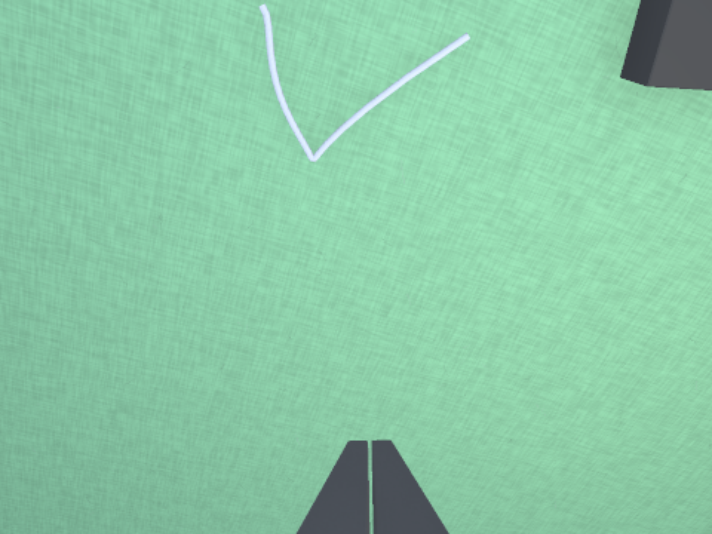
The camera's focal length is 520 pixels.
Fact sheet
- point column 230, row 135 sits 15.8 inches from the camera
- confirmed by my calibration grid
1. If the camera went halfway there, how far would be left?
7.9 inches.
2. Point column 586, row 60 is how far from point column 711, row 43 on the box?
3 inches.
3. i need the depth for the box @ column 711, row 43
12.7 inches.
